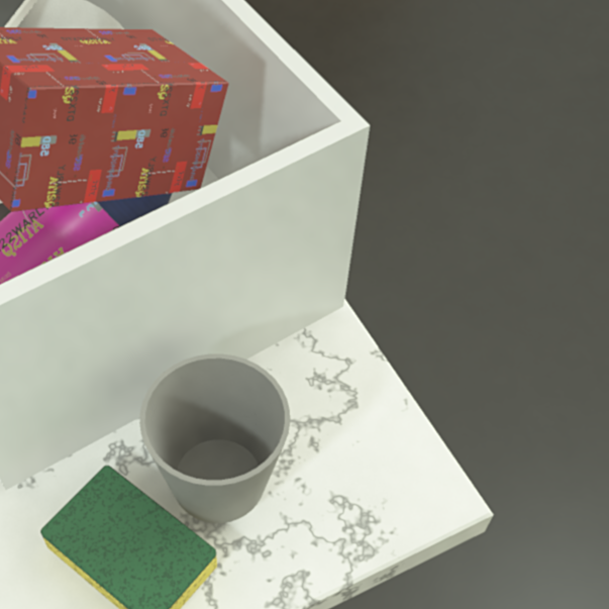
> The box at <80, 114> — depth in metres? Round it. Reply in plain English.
Around 0.49 m.
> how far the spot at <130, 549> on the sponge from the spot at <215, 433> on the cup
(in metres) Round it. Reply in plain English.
They're about 0.1 m apart.
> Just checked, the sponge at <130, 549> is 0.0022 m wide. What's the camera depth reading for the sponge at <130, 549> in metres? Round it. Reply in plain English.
The depth is 0.56 m.
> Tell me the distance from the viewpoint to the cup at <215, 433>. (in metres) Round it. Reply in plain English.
0.61 m or so.
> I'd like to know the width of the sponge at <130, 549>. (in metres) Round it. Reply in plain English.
Roughly 0.06 m. The 0.0022 m figure must have the wrong number or unit.
